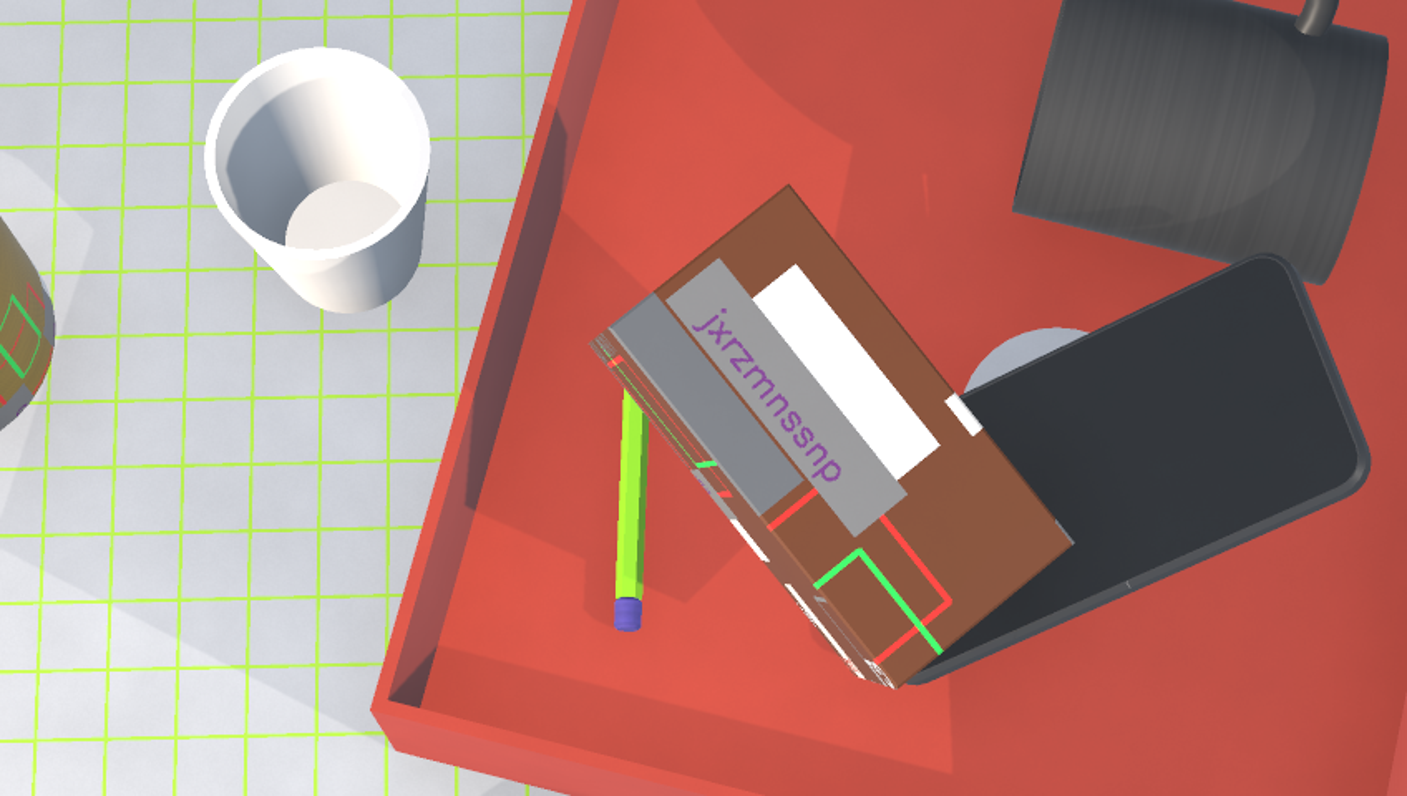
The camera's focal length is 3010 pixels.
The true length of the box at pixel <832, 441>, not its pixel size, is 125 mm.
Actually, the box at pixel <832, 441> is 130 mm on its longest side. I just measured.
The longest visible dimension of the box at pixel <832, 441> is 130 mm.
